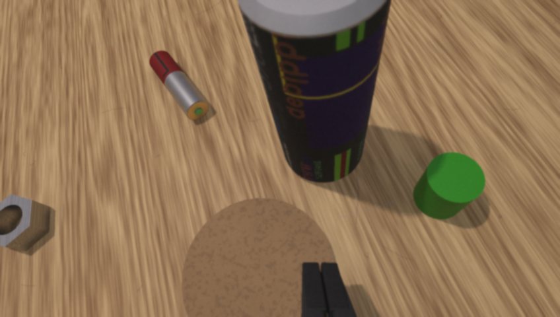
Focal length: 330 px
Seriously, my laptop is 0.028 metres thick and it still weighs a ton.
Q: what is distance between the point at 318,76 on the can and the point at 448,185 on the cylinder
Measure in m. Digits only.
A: 0.101
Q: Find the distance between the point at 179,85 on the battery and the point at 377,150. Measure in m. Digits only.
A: 0.149
